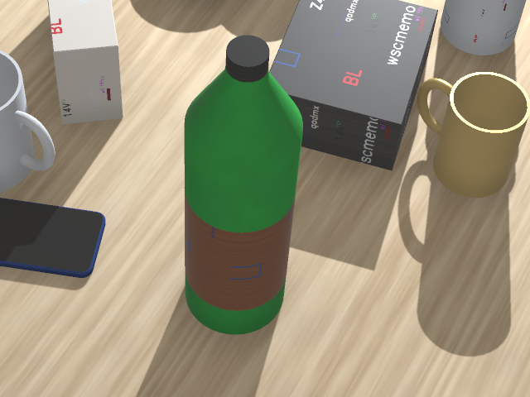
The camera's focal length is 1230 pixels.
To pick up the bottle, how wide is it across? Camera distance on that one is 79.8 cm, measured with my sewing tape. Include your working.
Depth ≈ 79.8 cm (from the question)
Edges: (185, 184), (296, 184)
Apparent size = 296 − 185 = 111 px
Physical size = depth × apparent size ÷ focal length = 79.8 × 111 ÷ 1230 = 7.2 cm
